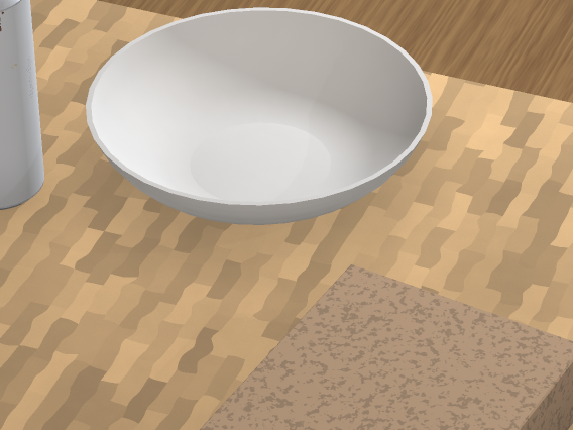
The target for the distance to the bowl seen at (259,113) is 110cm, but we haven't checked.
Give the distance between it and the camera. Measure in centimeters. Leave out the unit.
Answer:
160
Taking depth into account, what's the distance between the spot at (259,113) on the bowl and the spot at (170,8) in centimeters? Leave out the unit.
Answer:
127
